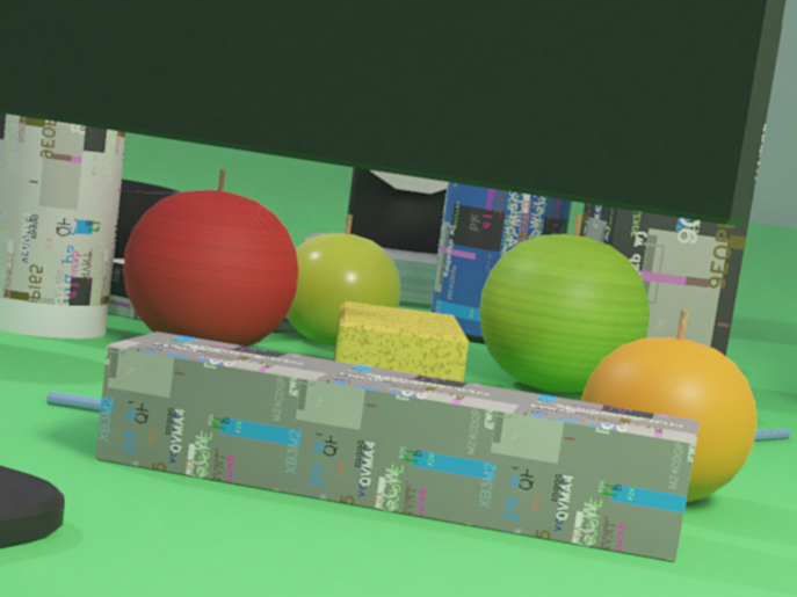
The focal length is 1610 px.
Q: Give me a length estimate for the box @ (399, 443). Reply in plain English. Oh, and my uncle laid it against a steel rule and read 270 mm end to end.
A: From what you told me, 270 mm.
